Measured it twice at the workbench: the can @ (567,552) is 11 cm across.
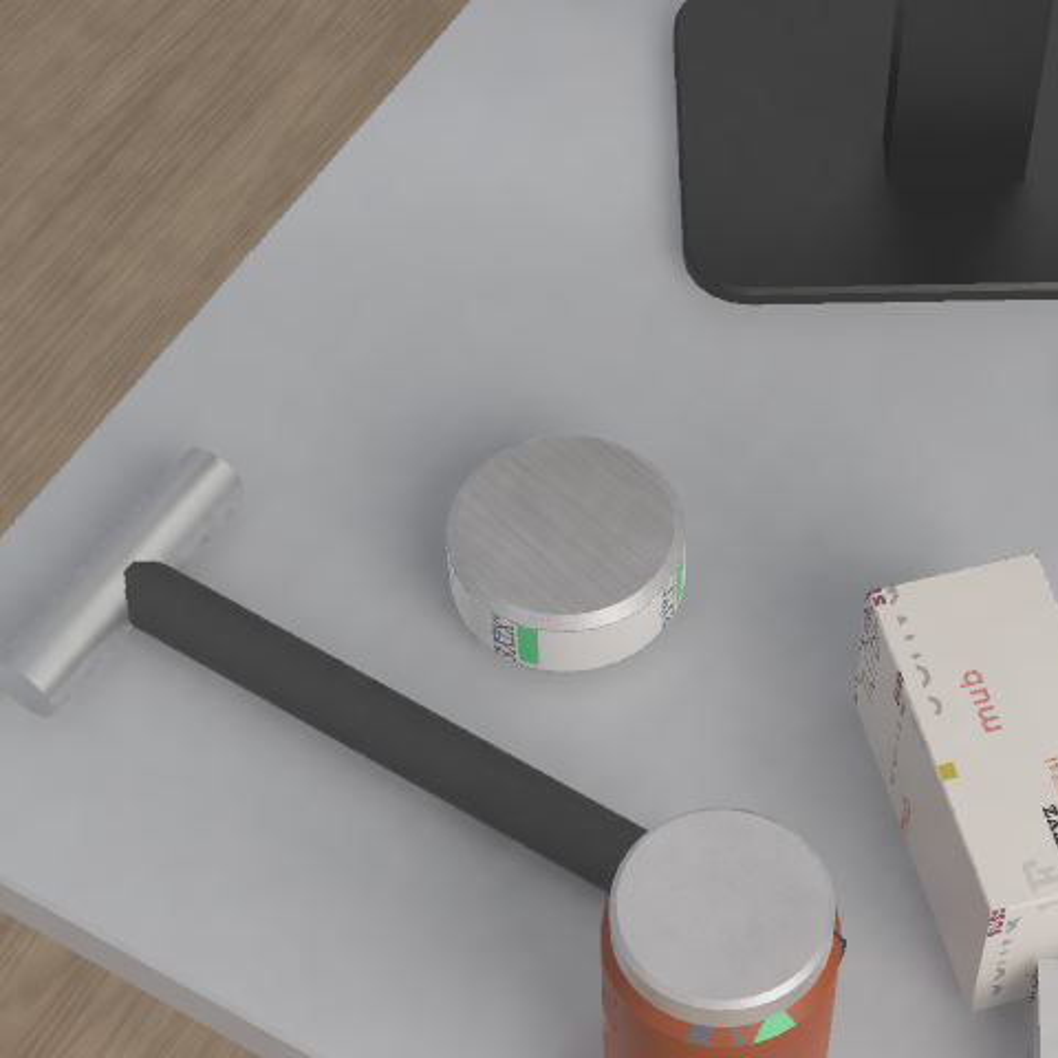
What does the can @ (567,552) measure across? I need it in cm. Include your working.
True size ≈ 11.0 cm, as given
So the width is 11.0 cm.
